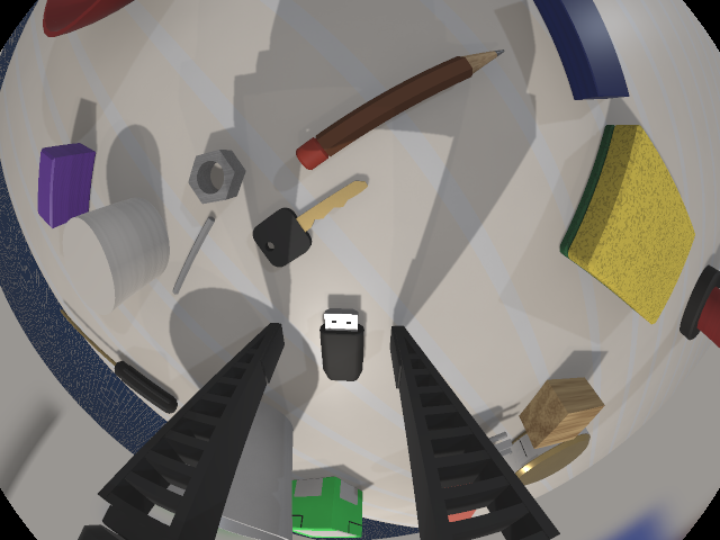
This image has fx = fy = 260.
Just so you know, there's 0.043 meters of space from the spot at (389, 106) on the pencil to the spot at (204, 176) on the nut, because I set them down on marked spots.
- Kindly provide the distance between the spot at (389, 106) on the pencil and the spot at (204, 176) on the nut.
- 0.043 meters
